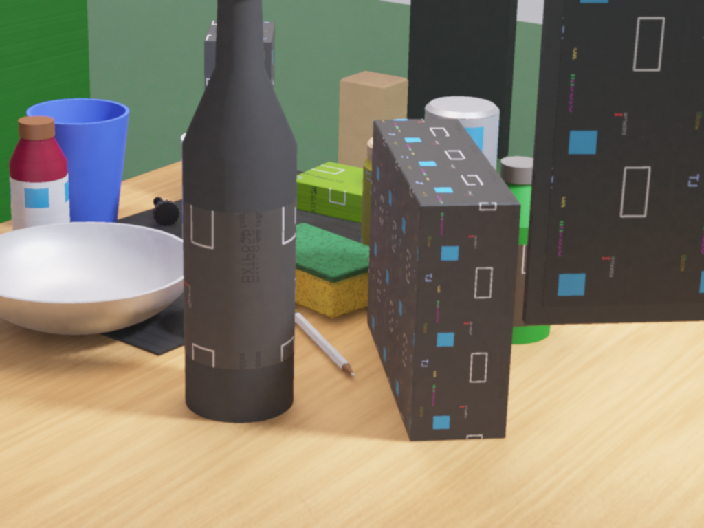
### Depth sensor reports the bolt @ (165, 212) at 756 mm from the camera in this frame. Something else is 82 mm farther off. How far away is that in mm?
That would be 838 mm.

